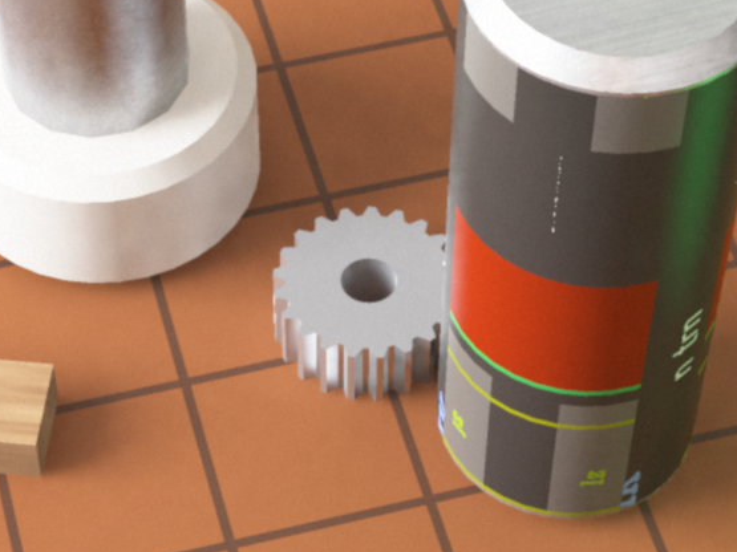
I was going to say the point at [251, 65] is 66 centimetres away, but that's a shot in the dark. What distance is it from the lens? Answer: 53.2 centimetres
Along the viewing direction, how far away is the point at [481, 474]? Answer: 49.4 centimetres
